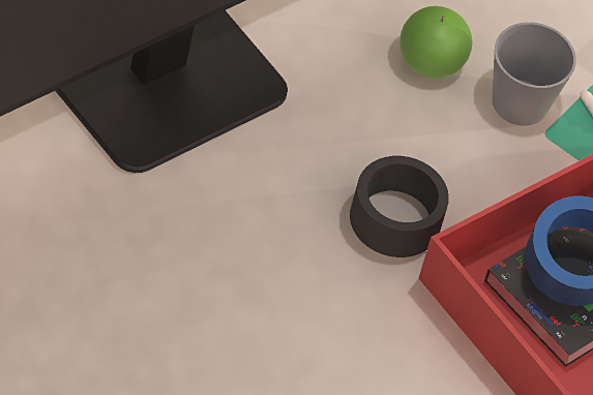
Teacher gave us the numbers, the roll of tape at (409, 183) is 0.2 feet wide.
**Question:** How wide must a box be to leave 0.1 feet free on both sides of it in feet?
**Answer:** 0.4

